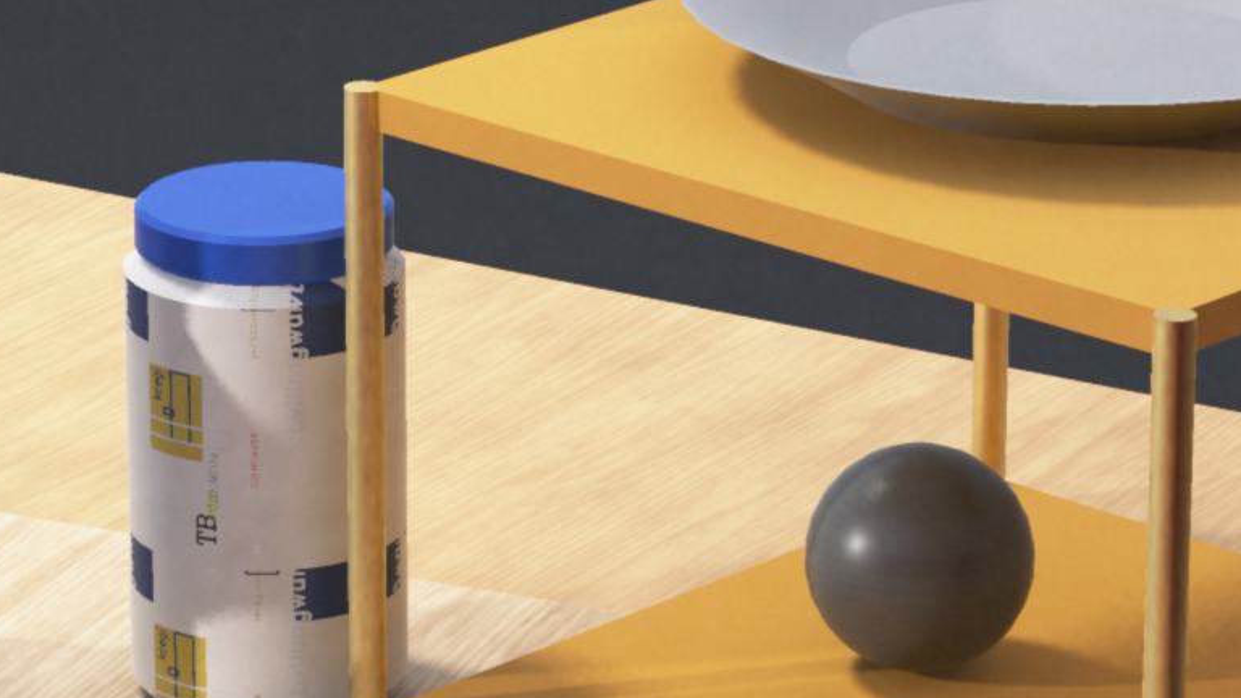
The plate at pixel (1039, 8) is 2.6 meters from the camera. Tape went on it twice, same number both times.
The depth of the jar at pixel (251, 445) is 2.6 meters.
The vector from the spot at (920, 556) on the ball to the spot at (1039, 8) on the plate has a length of 0.2 meters.
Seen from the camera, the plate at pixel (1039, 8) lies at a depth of 2.6 meters.
